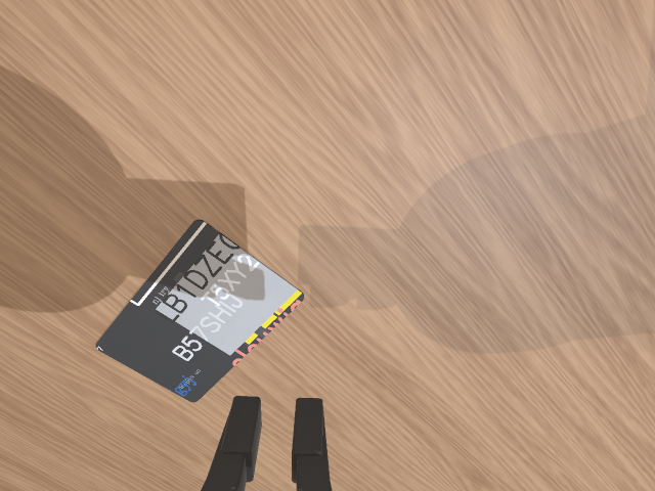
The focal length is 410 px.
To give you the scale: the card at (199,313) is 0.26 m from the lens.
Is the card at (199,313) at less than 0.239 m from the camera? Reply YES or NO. NO.
